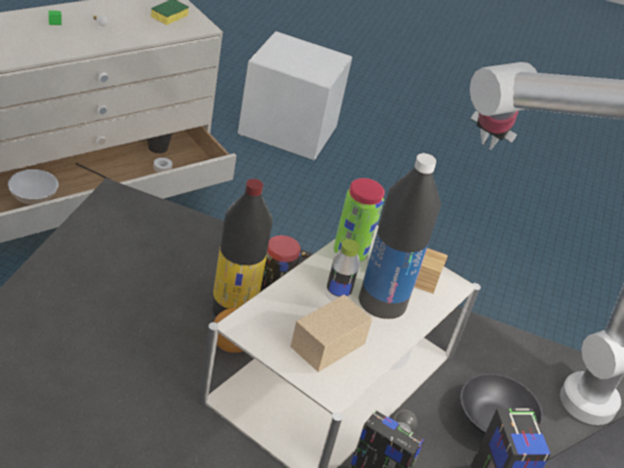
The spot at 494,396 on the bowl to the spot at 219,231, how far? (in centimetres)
67 cm
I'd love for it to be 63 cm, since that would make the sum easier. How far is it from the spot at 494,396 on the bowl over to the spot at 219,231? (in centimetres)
67 cm
